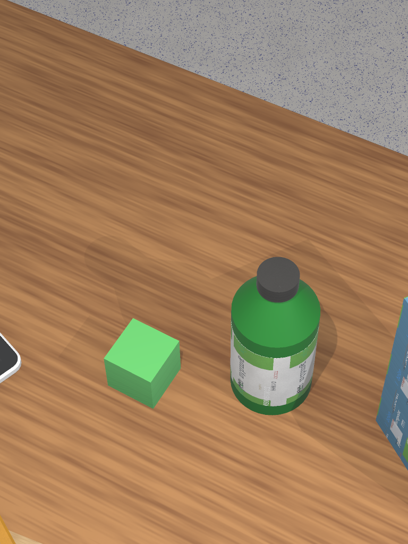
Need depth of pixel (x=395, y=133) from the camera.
The camera is 89.9 inches from pixel (x=395, y=133).
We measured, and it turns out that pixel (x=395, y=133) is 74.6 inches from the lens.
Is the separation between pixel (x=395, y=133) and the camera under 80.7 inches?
yes
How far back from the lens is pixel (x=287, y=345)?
That's 27.8 inches.
